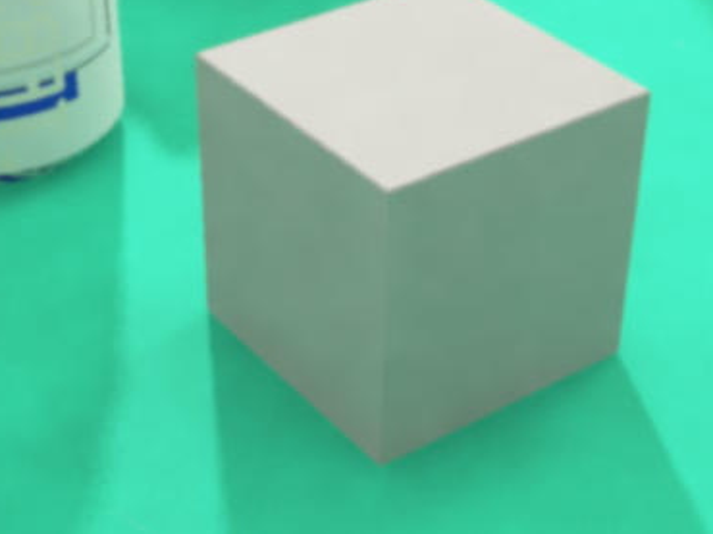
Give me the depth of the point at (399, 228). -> 263 mm.
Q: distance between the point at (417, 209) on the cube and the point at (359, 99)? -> 28 mm.
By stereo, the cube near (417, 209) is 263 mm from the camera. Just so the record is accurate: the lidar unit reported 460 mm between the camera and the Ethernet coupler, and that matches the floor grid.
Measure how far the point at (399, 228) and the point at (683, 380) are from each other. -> 76 mm.
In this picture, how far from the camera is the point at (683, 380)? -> 310 mm.
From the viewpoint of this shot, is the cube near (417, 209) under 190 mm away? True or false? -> False.
